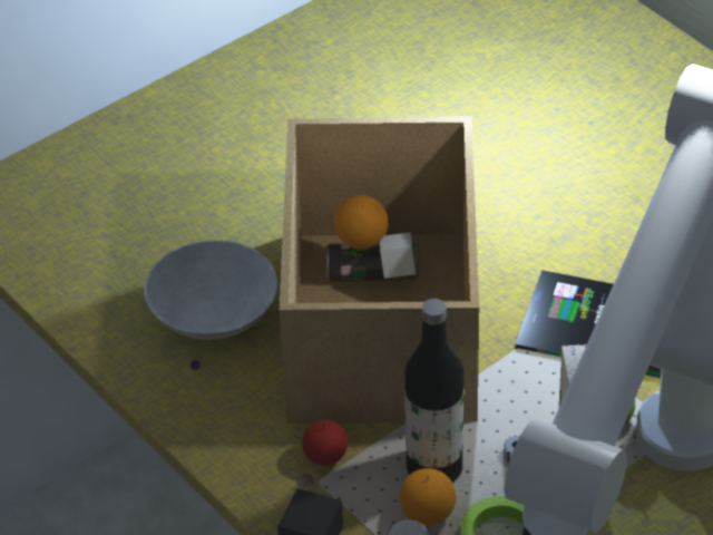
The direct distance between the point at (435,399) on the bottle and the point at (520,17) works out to 3.4 ft.
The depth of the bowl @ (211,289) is 11.5 ft.
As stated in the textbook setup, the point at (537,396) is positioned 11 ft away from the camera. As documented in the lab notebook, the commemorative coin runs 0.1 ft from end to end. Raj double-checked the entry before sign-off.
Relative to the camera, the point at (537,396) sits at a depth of 11 ft.
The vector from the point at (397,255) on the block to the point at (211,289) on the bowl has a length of 0.9 ft.
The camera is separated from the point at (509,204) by 11.9 ft.
